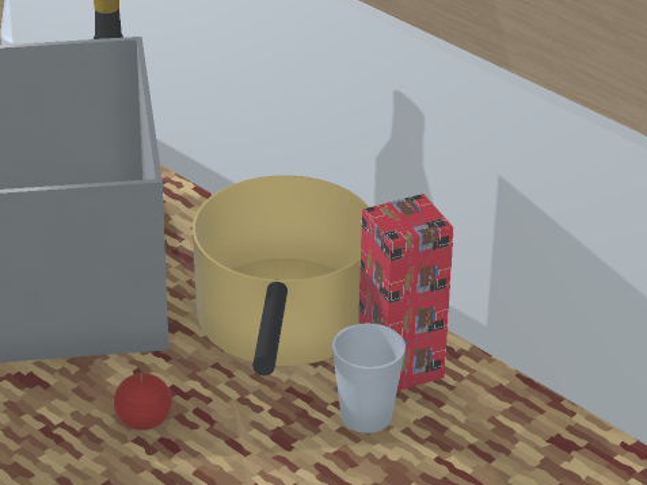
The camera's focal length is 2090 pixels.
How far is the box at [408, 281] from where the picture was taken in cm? 213
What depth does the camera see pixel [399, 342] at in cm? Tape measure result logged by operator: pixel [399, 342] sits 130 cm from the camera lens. 130
